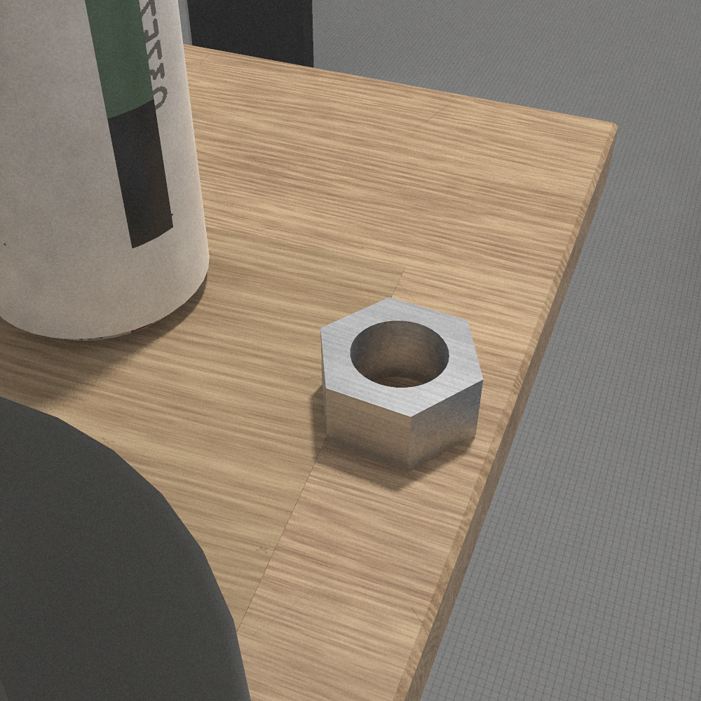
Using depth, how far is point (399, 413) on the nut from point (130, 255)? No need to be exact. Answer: 9 centimetres
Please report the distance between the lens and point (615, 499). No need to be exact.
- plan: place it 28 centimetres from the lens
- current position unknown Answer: 142 centimetres
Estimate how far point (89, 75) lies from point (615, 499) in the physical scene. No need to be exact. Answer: 133 centimetres
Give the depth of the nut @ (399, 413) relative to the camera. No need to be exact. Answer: 22 centimetres
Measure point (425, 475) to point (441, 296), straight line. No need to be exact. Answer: 7 centimetres
